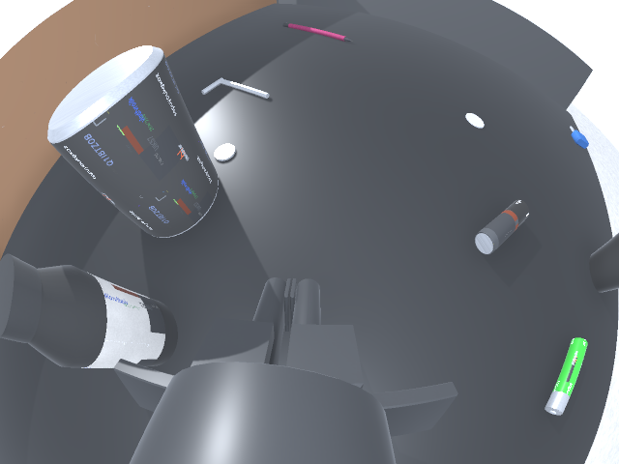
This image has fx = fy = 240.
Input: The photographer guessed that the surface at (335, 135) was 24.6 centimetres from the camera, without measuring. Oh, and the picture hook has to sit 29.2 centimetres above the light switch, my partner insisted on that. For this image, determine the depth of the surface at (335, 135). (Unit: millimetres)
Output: 194 mm
